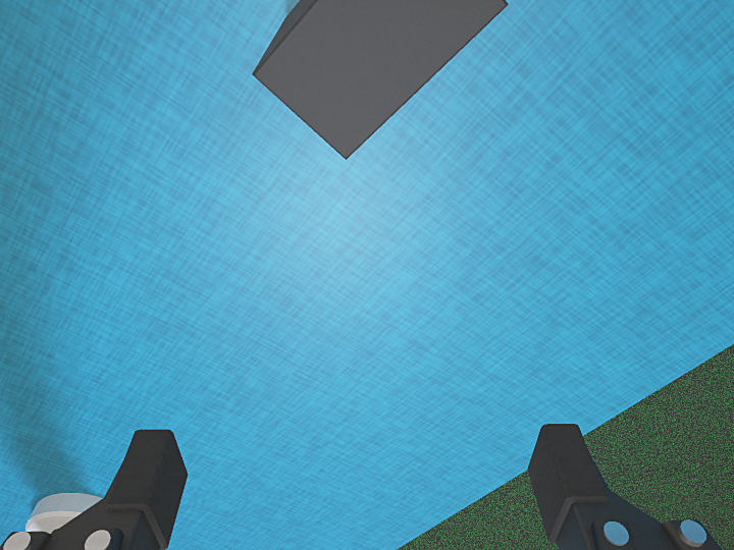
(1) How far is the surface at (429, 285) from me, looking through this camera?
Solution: 0.33 m.
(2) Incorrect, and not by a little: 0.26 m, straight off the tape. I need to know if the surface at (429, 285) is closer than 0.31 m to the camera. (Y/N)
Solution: Y.
